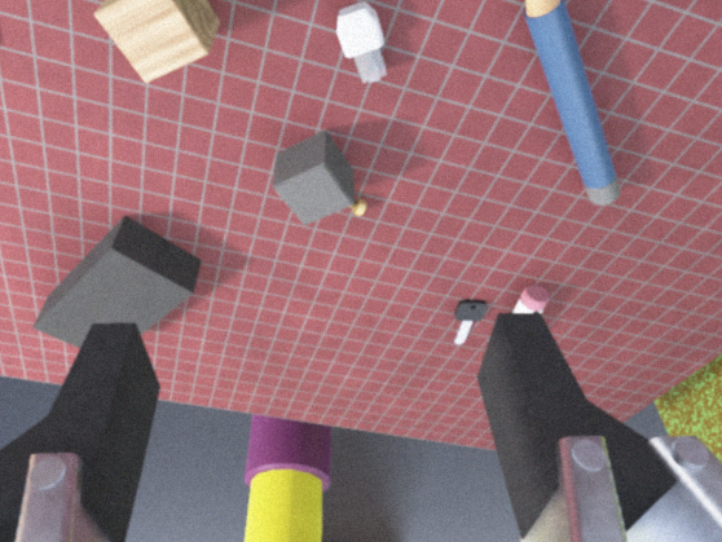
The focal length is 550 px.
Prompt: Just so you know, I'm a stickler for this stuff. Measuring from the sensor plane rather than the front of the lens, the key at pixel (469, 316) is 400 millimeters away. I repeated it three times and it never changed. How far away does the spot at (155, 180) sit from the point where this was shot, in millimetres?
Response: Approximately 306 mm

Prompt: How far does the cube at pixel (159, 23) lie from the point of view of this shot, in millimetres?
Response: Approximately 209 mm

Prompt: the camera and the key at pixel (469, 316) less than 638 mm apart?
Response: Yes

